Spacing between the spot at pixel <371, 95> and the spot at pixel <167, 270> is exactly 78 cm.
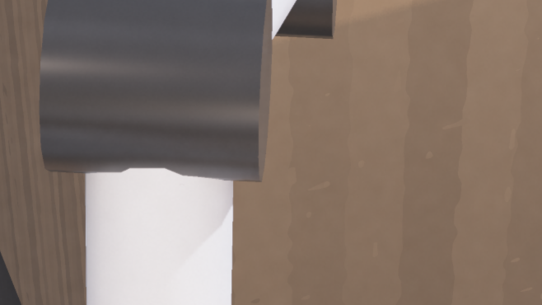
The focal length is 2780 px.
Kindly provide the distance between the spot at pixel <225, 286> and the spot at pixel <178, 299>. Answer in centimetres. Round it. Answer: Roughly 2 cm.
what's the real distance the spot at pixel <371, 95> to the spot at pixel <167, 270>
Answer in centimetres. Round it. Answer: 78 cm.
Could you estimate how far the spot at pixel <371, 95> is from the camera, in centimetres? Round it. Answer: Roughly 156 cm.
